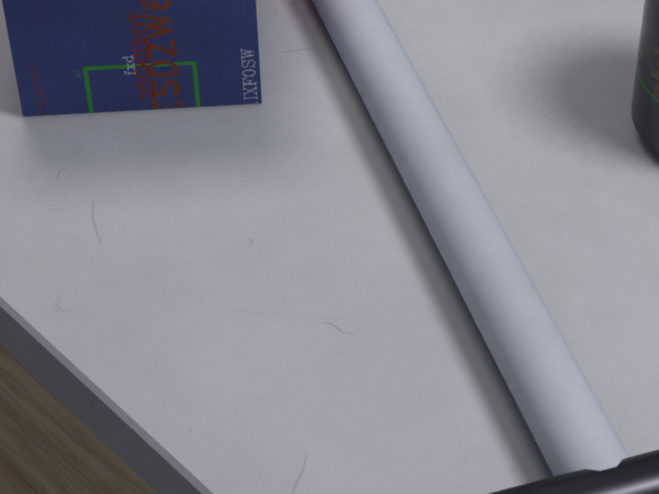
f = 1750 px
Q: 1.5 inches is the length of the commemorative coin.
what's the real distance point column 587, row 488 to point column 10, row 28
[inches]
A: 11.9 inches
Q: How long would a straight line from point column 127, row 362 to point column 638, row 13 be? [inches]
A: 11.5 inches
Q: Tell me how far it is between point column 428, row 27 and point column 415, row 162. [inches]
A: 4.7 inches
